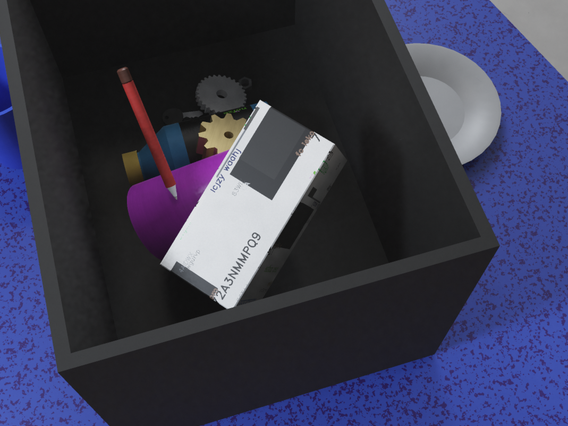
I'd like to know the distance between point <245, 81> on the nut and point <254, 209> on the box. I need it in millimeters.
291 mm.
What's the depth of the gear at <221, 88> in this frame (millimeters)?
751 mm.
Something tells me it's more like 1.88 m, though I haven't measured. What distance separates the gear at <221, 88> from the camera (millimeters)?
751 mm.
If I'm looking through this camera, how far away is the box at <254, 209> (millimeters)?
507 mm.
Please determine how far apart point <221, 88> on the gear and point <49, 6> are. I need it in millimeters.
172 mm.
